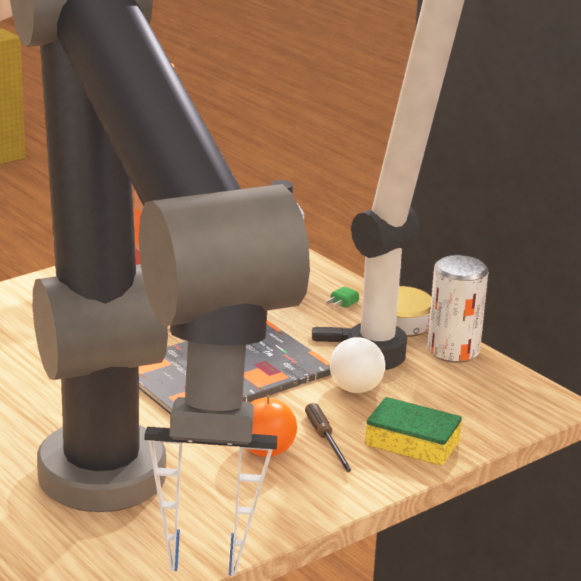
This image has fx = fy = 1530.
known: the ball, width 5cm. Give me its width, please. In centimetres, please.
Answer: 5
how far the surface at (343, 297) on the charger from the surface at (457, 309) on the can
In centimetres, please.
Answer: 16
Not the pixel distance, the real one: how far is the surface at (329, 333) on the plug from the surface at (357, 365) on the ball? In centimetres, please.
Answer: 12
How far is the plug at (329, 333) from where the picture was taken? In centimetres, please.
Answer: 150
